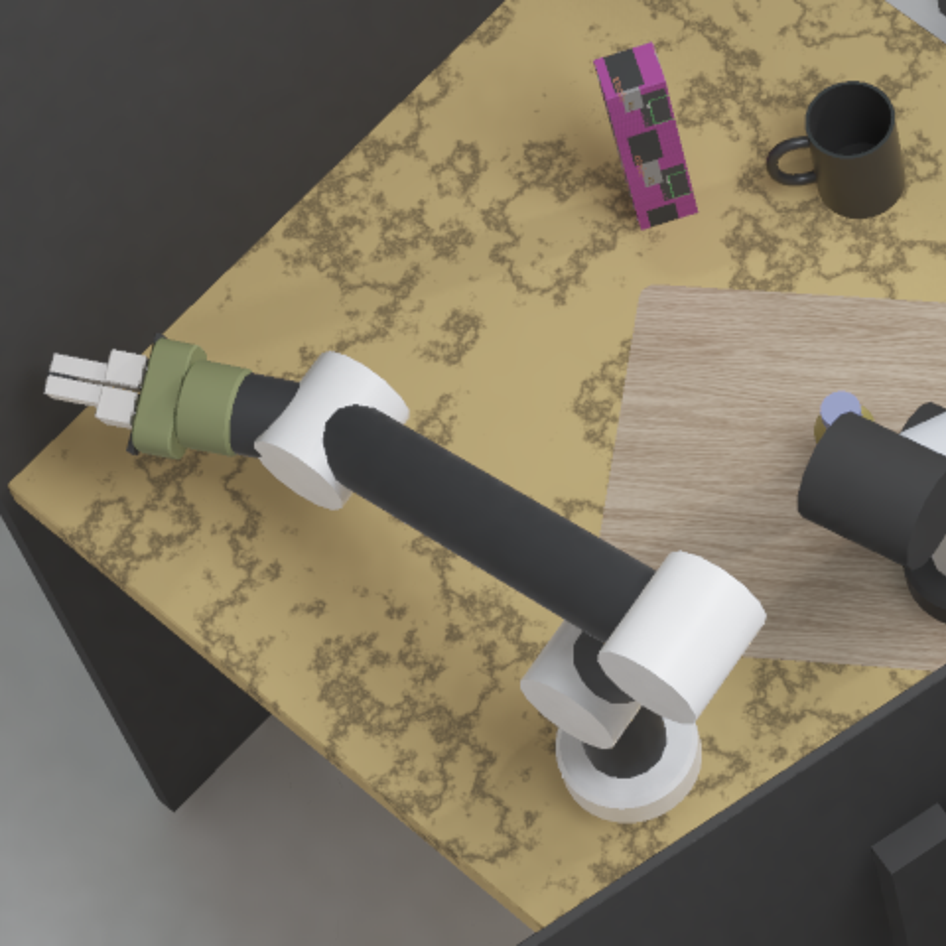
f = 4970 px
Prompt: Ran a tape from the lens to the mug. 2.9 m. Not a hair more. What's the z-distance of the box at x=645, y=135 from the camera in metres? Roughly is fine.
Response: 2.8 m

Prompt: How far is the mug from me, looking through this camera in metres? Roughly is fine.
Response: 2.9 m

